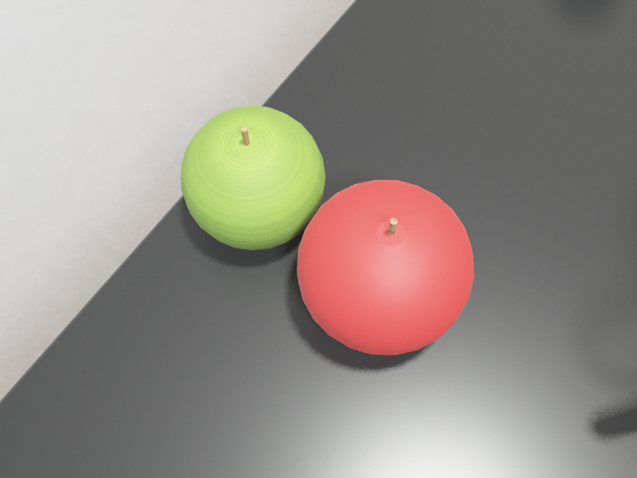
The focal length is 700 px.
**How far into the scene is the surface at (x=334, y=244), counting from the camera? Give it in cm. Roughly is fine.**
25 centimeters

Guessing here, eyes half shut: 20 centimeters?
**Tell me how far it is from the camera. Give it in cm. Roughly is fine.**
25 centimeters

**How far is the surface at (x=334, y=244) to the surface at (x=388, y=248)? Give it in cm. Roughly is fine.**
2 centimeters

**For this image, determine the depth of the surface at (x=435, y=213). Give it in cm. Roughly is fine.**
26 centimeters

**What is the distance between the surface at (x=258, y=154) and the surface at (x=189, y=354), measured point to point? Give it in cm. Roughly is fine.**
9 centimeters

